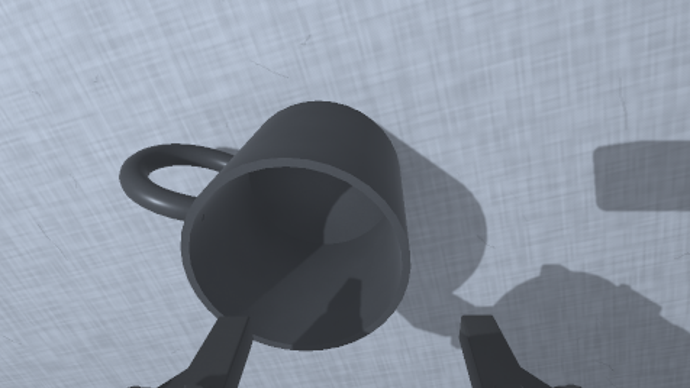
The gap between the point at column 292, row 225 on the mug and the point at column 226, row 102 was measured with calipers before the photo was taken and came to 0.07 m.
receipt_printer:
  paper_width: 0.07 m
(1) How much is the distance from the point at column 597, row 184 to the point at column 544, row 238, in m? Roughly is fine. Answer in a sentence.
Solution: I get 0.04 m.
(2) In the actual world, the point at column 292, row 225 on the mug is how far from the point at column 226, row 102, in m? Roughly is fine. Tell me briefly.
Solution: Straight line: 0.07 m.
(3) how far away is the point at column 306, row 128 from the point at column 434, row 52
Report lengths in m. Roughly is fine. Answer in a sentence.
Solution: It comes to 0.07 m.
